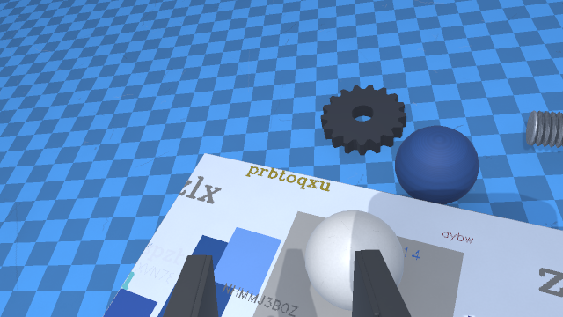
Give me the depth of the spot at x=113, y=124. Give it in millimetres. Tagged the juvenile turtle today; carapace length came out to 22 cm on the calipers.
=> 344 mm.
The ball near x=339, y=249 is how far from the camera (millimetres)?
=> 171 mm.
